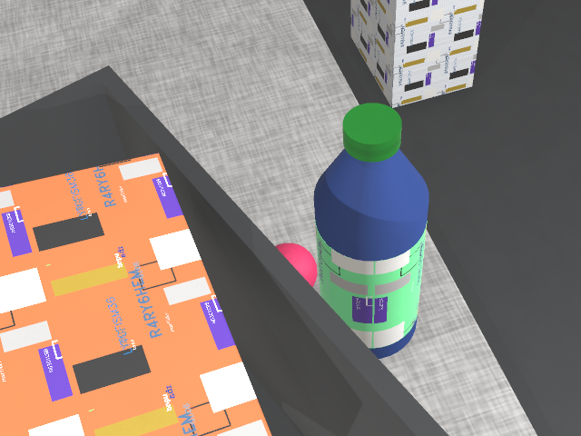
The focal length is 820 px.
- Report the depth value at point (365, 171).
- 16.7 in.
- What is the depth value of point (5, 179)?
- 18.8 in.
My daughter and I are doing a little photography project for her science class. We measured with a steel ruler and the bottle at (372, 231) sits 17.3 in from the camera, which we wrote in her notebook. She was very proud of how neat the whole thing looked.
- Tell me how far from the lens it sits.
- 17.3 in.
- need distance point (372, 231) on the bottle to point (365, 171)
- 1.4 in.
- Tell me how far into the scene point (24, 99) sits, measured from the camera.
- 28.7 in.
